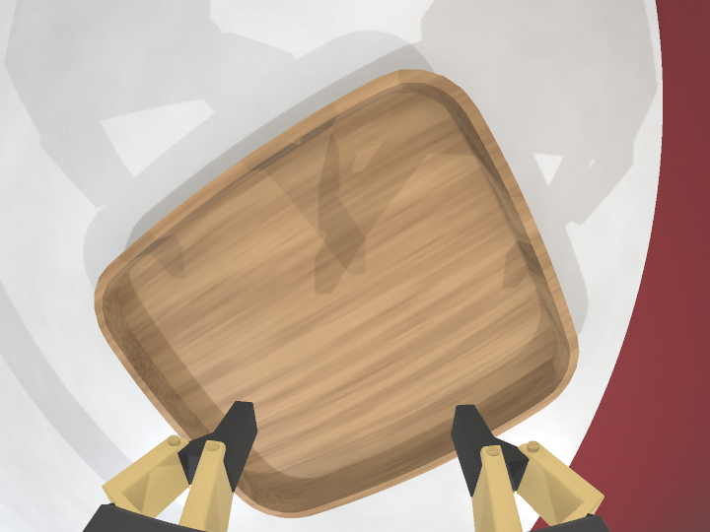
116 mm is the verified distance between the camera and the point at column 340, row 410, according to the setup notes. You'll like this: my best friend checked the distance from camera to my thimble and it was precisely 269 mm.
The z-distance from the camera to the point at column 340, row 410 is 116 mm.
